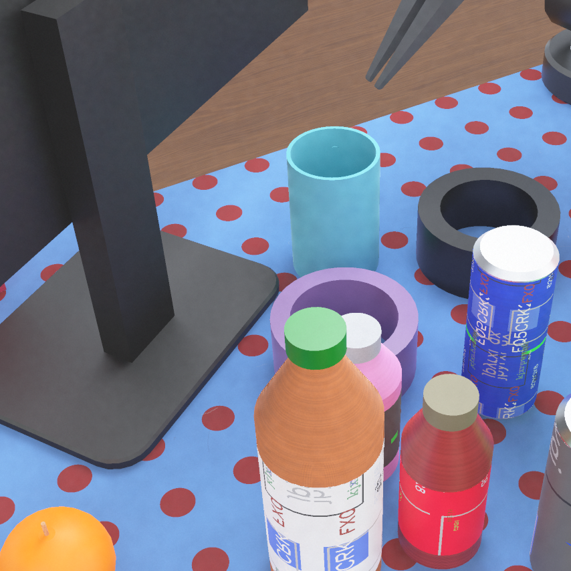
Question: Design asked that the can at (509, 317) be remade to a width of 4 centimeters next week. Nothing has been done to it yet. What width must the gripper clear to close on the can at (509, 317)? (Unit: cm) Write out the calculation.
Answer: Distance ~ 65.2 cm
Endpoints: (466, 315), (547, 328)
Apparent span = sqrt((547 - 466)**2 + (328 - 315)**2) = 82 px
Focal length ~ 1020 px
Physical span = distance * apparent span / focal length = 65.2 * 82 / 1020 = 5.2 cm
